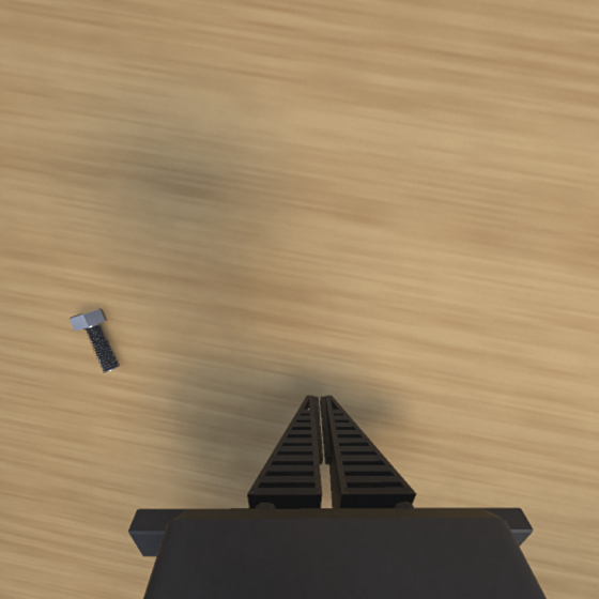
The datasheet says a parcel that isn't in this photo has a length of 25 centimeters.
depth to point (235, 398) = 15.1 centimeters
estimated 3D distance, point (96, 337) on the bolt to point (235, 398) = 7.1 centimeters
